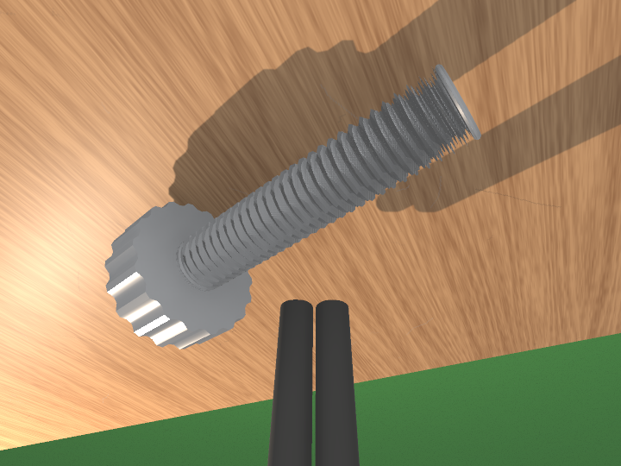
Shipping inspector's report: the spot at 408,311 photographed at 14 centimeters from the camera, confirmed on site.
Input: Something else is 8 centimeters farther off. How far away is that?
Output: Going by the figure you gave, it's 22 centimeters.
